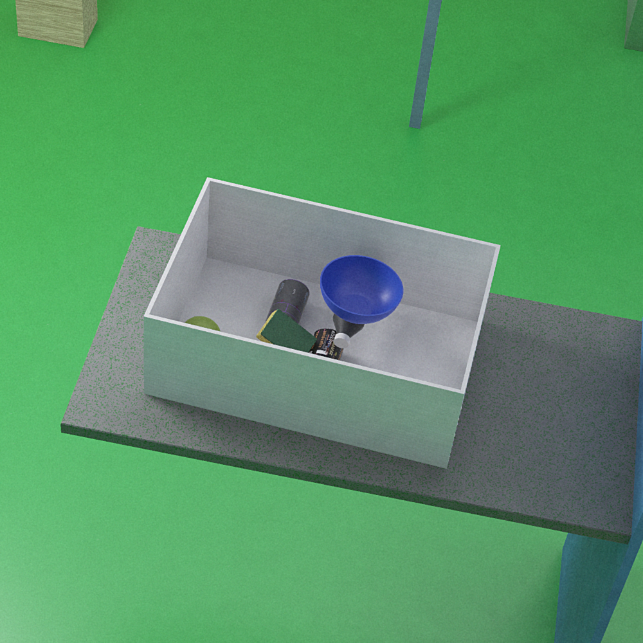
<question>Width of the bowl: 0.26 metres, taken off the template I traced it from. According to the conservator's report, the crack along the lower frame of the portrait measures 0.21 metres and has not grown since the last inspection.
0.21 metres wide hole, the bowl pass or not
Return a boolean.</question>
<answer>False</answer>
